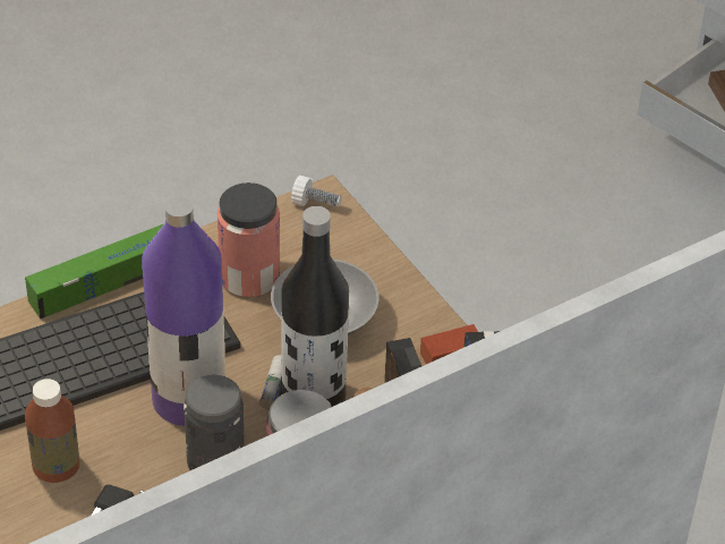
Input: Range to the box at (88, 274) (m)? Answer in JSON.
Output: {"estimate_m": 2.41}
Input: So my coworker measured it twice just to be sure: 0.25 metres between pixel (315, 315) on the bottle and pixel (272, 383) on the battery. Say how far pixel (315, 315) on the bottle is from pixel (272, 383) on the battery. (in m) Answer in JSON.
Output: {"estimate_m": 0.25}
